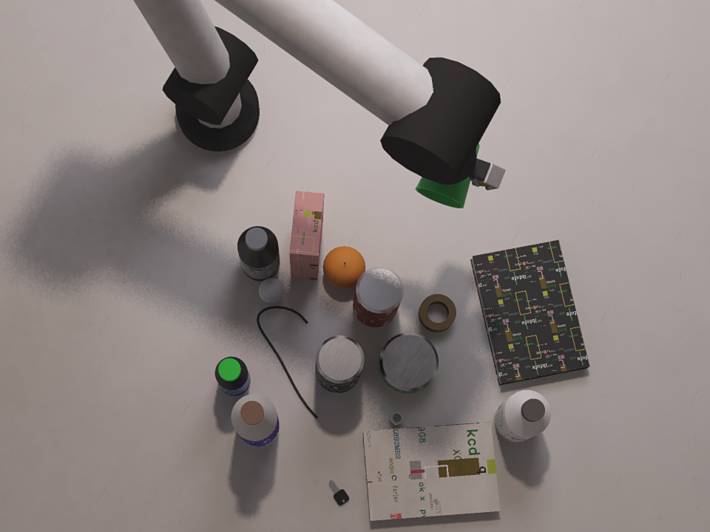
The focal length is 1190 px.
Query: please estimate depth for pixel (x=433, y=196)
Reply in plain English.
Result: I'd say 1.54m.
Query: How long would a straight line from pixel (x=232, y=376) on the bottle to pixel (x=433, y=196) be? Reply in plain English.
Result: Just about 0.36m.
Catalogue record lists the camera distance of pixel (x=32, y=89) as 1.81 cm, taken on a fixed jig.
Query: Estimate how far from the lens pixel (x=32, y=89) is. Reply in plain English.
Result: I think there's been a mix-up: it looks like 1.81m, not 1.81 cm.
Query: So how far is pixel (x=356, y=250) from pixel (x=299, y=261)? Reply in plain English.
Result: approx 0.12m
